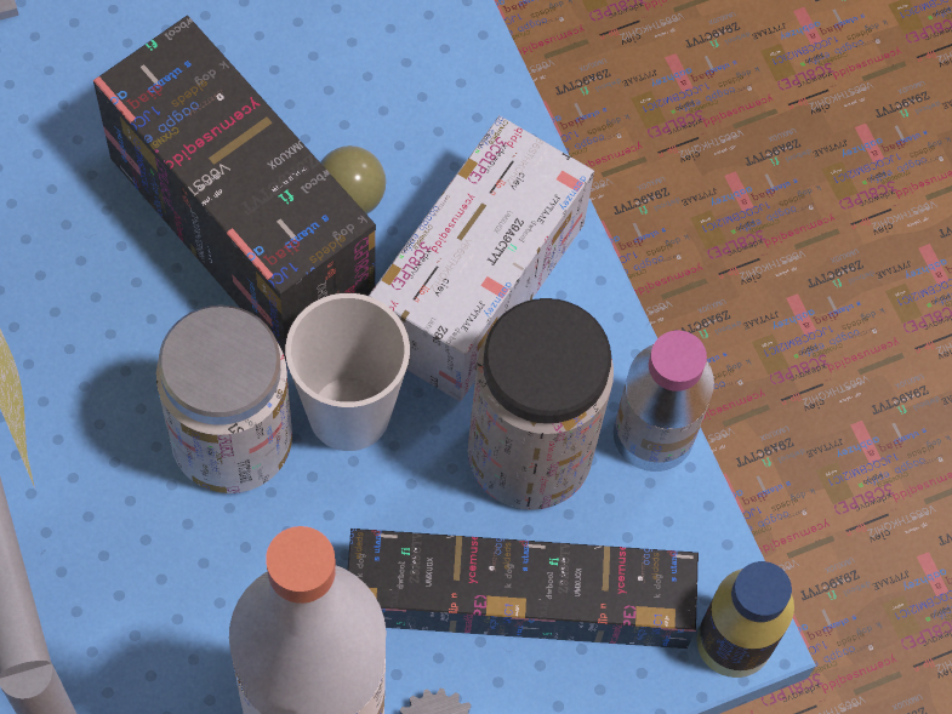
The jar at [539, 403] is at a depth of 1.172m.
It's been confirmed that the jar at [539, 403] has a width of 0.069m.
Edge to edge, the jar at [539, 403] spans 0.069m.
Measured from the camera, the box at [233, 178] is 1.259m away.
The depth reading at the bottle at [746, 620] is 1.195m.
